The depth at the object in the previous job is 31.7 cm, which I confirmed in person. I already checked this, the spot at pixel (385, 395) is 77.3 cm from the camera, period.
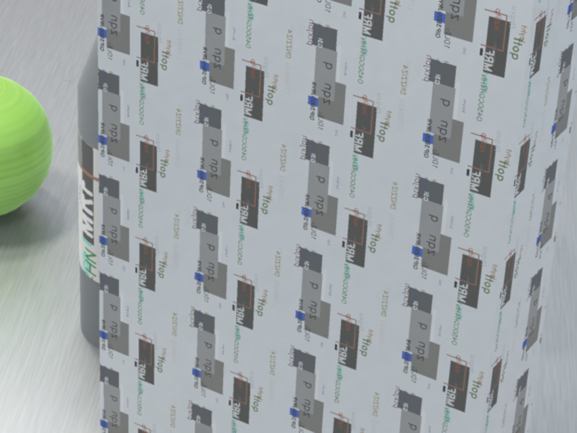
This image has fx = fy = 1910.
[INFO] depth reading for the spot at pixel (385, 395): 77.3 cm
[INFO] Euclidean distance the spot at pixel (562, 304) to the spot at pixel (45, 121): 28.9 cm
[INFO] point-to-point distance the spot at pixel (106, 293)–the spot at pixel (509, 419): 18.4 cm
